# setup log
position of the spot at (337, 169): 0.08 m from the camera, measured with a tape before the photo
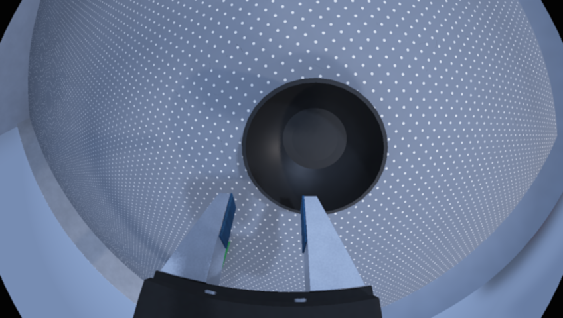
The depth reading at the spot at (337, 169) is 0.08 m.
